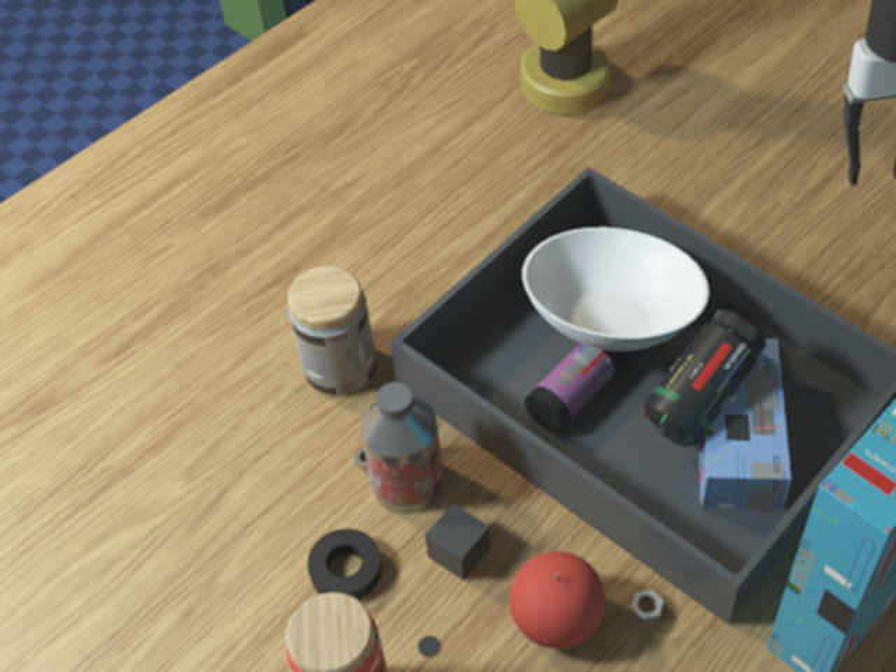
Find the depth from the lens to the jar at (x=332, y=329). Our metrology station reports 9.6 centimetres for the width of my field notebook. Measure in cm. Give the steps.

Physical size ~ 7.1 cm
Opposite edges: (295, 338), (370, 323)
Apparent size = sqrt((370 - 295)**2 + (338 - 323)**2) = 76 px
Focal length ~ 1310 px
Distance = focal length * physical size / apparent size = 1310 * 7.1 / 76 = 122.4 cm
